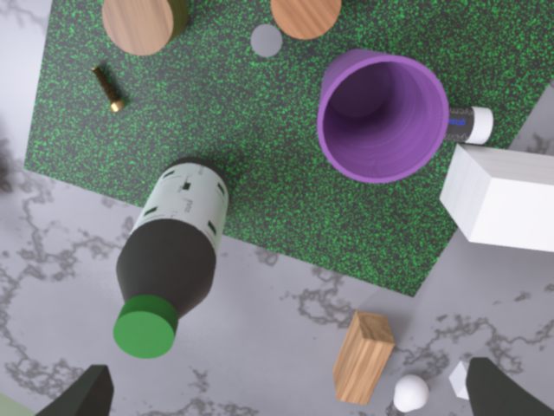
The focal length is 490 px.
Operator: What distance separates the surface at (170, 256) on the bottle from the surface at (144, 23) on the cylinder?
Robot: About 13.6 cm.
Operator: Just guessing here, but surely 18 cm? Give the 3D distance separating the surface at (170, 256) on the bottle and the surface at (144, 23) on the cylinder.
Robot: About 13.6 cm.
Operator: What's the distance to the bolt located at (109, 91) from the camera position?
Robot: About 35.2 cm.
